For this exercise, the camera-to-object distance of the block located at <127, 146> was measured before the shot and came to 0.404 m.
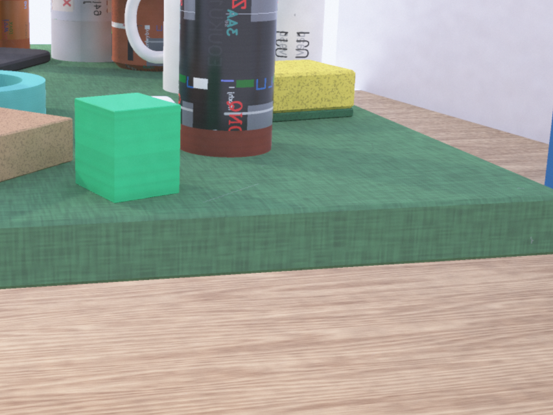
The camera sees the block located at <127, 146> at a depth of 0.404 m.
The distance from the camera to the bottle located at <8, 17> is 0.935 m.
